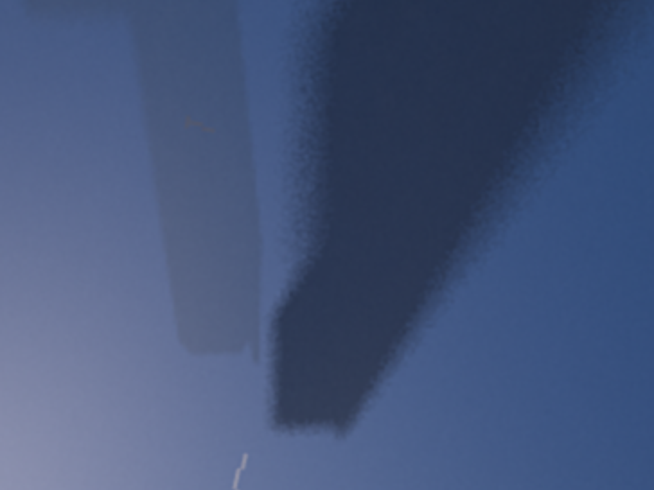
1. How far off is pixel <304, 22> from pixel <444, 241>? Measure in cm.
3.5 centimeters.
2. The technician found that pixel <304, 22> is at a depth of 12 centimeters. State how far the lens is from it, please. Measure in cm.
12 centimeters.
